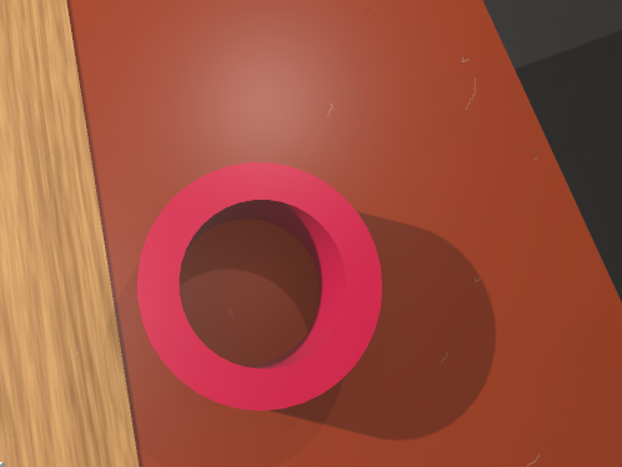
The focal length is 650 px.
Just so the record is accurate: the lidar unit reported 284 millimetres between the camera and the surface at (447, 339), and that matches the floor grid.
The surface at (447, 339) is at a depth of 284 millimetres.
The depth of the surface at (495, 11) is 916 millimetres.
